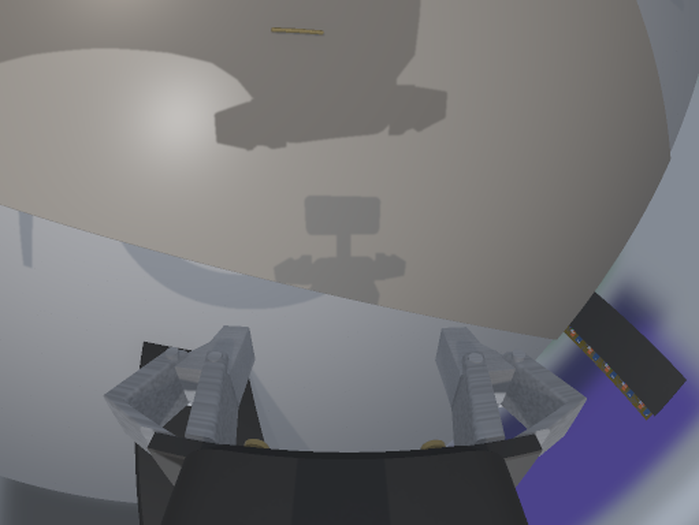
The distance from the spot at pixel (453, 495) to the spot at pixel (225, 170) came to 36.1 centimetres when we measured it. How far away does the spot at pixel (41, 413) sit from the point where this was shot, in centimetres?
approx. 156 centimetres
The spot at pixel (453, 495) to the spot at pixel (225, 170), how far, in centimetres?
36.1 centimetres
